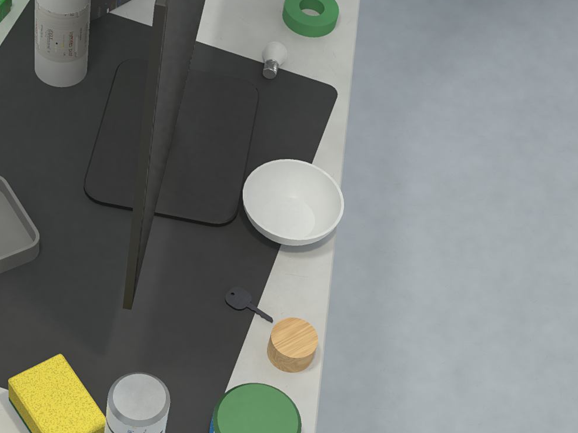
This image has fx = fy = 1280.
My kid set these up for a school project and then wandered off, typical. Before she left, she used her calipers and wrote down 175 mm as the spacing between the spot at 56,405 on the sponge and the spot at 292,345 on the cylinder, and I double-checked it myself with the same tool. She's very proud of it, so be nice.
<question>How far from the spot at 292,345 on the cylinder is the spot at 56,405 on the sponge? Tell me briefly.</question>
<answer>175 mm</answer>
